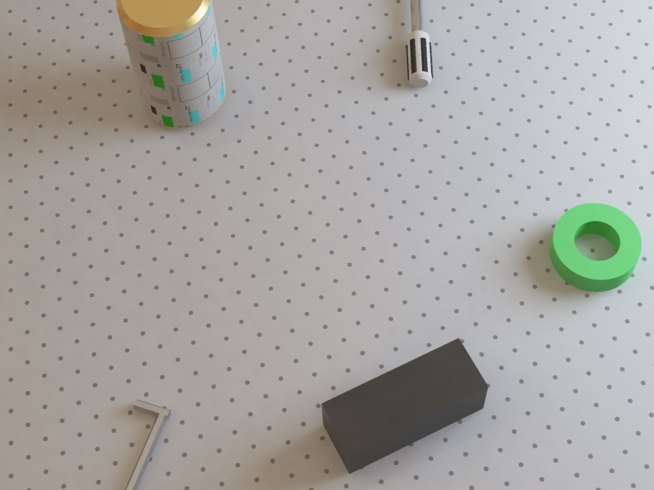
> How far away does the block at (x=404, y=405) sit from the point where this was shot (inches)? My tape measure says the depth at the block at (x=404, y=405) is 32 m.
About 32.3 in, going by the photo. Is 32 m a typo?
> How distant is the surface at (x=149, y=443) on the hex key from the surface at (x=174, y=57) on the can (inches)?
10.6 in
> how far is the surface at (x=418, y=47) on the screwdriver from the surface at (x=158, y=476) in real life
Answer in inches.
15.1 in
